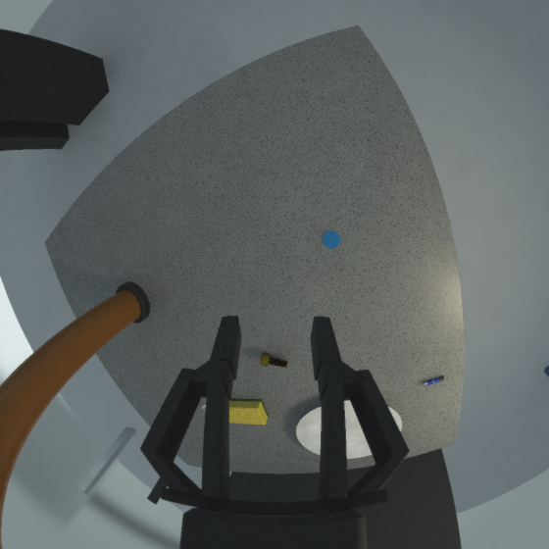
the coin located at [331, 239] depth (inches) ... 13.4
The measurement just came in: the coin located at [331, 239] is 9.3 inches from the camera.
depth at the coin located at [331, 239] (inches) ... 9.3
